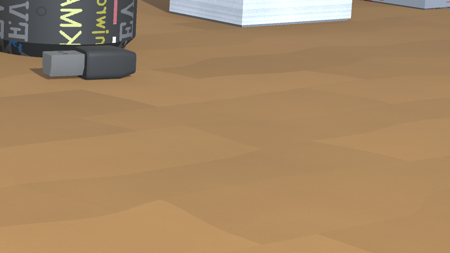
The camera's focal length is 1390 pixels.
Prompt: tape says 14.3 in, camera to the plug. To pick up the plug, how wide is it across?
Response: ~0.3 in

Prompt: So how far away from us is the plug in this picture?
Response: 14.3 in

